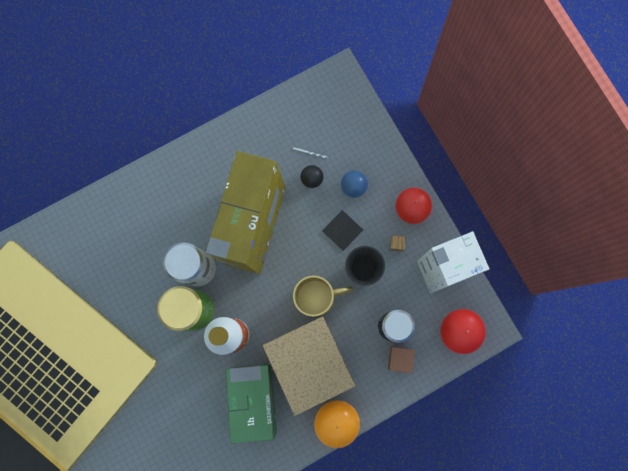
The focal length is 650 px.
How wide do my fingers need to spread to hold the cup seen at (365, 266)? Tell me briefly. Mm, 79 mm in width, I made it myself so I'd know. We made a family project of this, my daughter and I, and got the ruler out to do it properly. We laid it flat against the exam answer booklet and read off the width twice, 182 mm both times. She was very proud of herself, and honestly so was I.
Using the given value, 79 mm.

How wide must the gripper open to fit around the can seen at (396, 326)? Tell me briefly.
66 mm wide.

